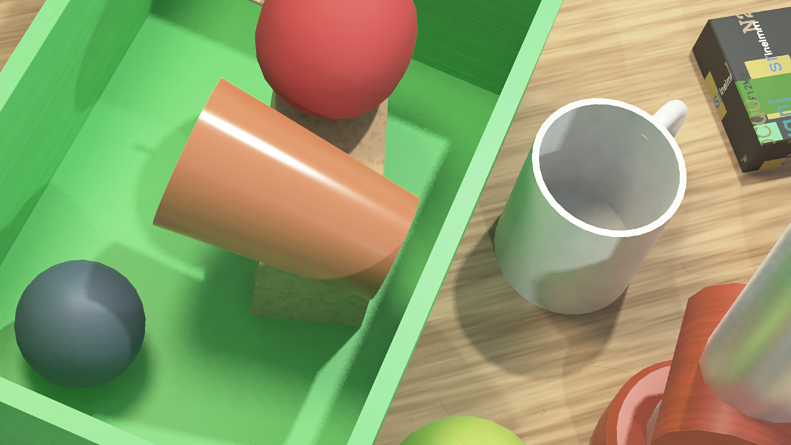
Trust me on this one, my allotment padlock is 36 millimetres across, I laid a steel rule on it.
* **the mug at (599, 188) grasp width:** 70 millimetres
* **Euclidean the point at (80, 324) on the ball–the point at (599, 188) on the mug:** 272 millimetres
